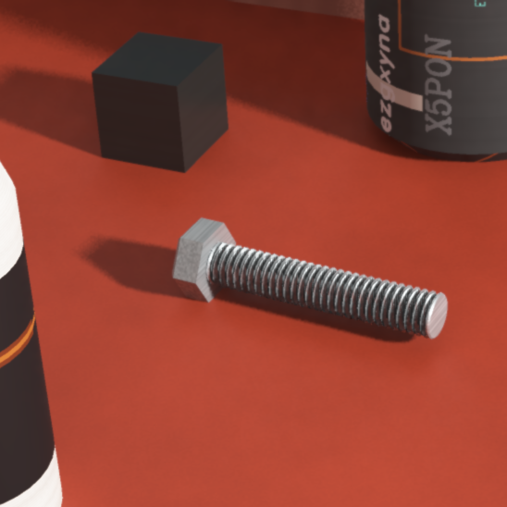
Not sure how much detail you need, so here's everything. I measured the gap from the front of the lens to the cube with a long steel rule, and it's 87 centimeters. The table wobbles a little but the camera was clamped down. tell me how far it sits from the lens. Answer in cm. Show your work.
Distance from the camera = 87.0 cm, as given
Answer: 87.0 cm
